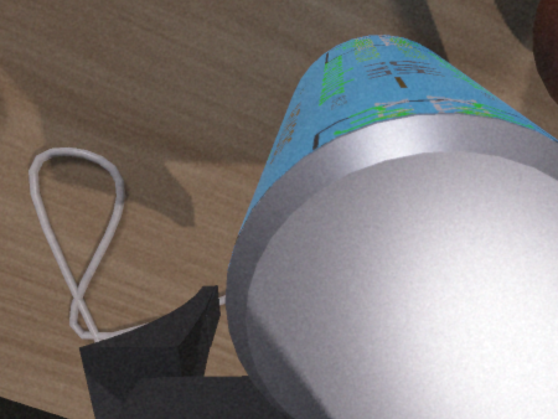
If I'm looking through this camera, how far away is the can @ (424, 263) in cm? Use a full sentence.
Relative to the camera, the can @ (424, 263) sits at a depth of 7.1 cm.
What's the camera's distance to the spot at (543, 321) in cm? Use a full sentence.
The depth of the spot at (543, 321) is 7.3 cm.
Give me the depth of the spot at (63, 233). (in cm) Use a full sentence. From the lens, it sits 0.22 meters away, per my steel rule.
Relative to the camera, the spot at (63, 233) sits at a depth of 22 cm.
